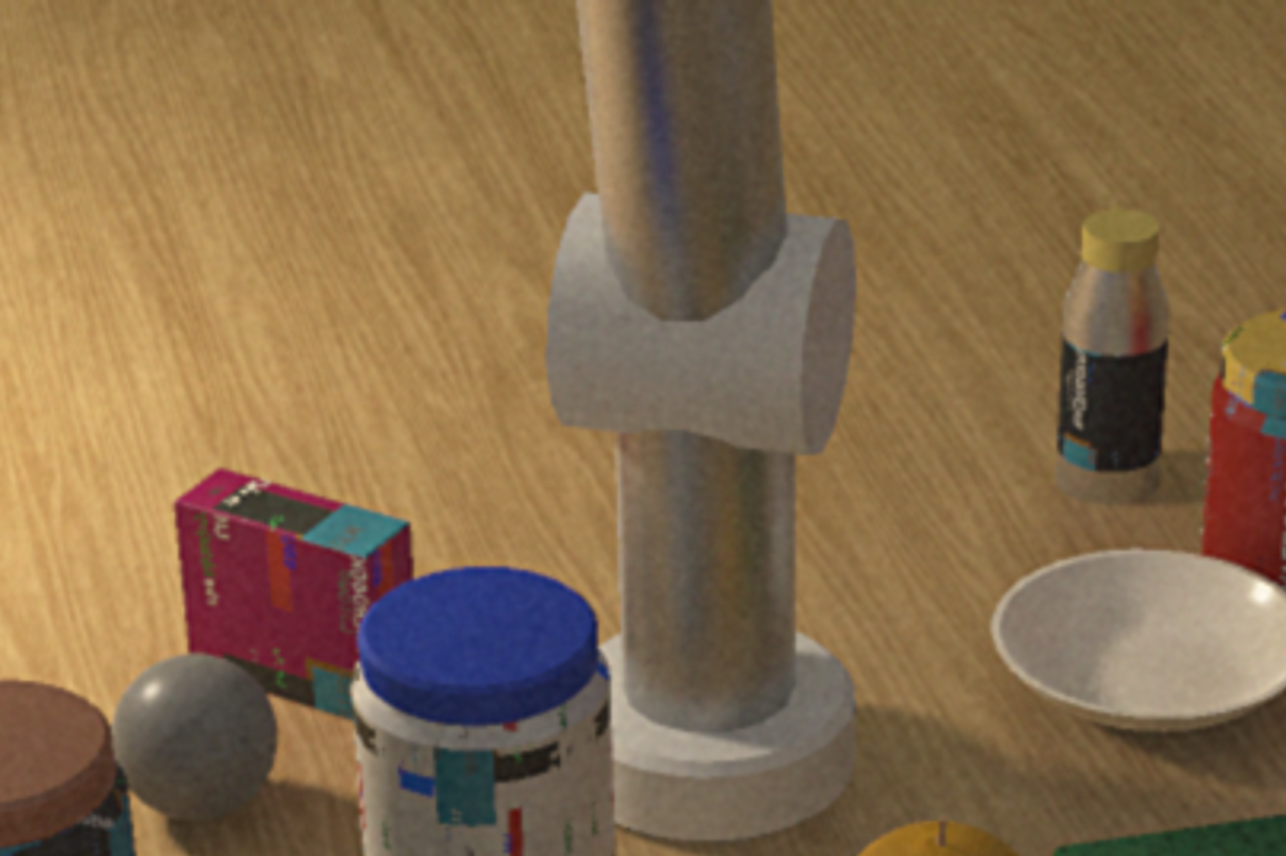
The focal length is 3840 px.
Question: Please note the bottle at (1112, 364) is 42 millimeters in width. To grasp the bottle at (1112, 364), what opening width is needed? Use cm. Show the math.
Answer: Actual size: about 4.2 cm (from the question)
Answer: 4.2 cm
